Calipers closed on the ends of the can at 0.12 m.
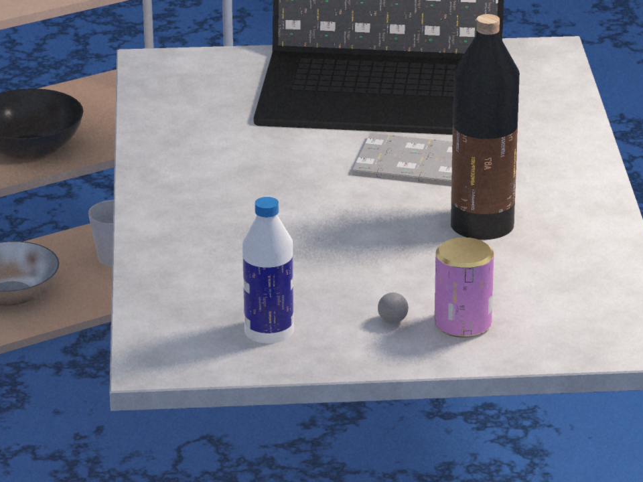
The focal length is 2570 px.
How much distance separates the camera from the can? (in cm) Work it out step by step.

Actual size ≈ 12.0 cm (given)
Endpoints: (462, 337), (465, 238)
Apparent size = √((465 − 462)² + (337 − 238)²) = 99 px
Distance from the camera = focal length × actual size ÷ apparent size = 2570 × 12.0 ÷ 99 = 311.5 cm
